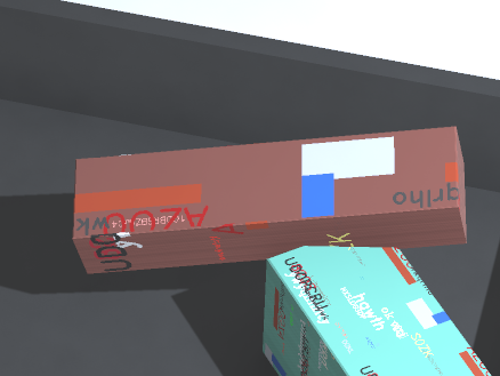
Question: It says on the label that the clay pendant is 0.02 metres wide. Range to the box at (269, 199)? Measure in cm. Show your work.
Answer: Real size ~ 5.8 cm
Edge pixels: (263, 143), (272, 256)
Size in the image = sqrt((272 - 263)**2 + (256 - 143)**2) = 113 px
Focal length ~ 3080 px
Depth = focal length * real size / size in the image = 3080 * 5.8 / 113 = 158.1 cm
